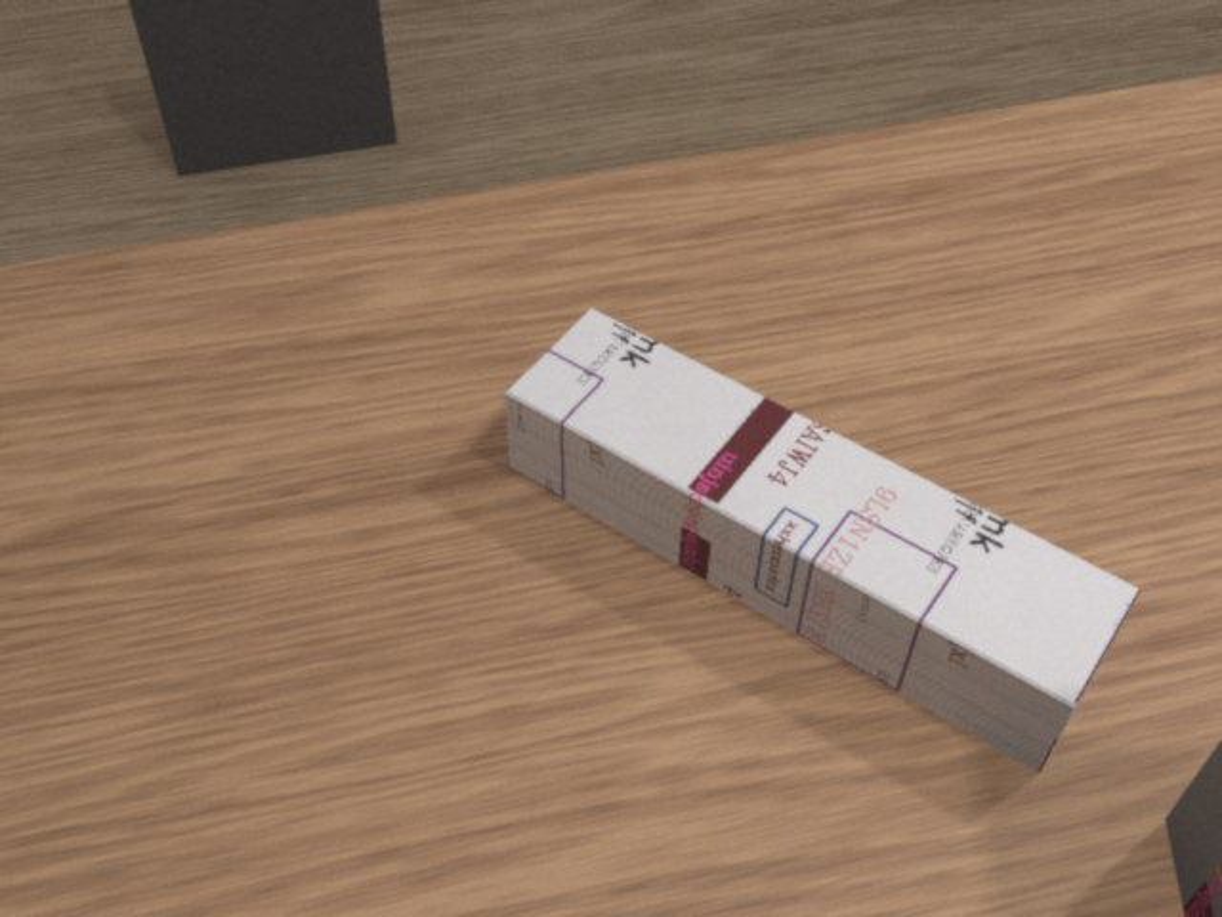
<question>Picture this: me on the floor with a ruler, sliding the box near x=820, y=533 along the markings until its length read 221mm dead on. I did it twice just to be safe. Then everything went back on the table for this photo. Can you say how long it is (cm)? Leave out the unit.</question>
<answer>22.1</answer>
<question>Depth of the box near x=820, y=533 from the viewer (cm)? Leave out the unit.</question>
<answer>48.3</answer>
